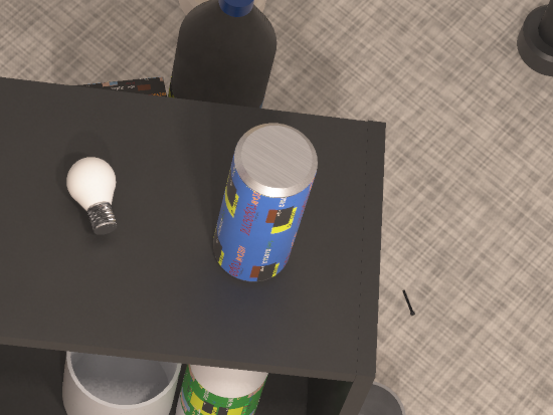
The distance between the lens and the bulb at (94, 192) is 1.39 m.
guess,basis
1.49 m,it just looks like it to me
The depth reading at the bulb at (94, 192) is 1.39 m.
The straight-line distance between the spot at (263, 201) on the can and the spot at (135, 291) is 0.14 m.
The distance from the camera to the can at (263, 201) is 1.3 m.
